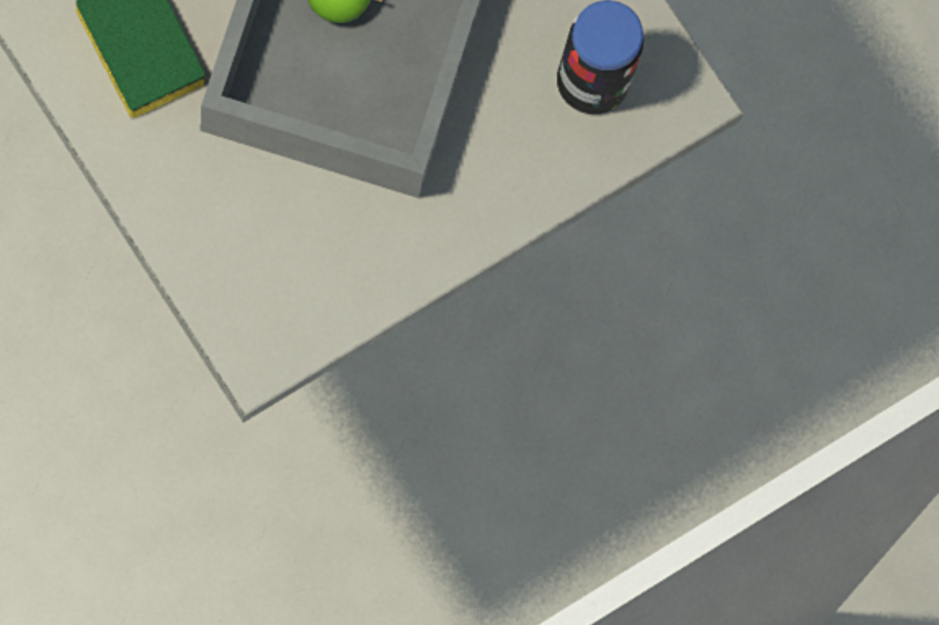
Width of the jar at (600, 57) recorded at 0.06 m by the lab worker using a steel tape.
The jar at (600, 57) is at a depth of 3.44 m.
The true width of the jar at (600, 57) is 0.06 m.
